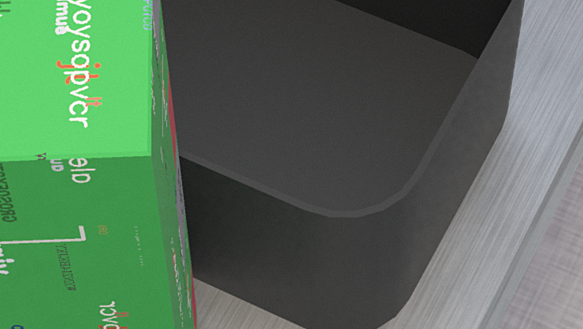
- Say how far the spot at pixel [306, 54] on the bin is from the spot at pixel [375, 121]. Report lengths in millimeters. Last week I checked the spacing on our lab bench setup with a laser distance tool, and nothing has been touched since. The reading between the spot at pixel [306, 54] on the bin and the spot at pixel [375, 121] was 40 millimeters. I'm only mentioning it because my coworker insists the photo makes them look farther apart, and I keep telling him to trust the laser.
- Using the given value, 40 millimeters.
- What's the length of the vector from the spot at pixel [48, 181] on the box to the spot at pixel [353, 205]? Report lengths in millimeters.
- It comes to 232 millimeters.
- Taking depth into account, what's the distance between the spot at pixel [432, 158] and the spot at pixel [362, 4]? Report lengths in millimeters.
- 135 millimeters
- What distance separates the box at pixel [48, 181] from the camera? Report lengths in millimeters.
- That's 416 millimeters.
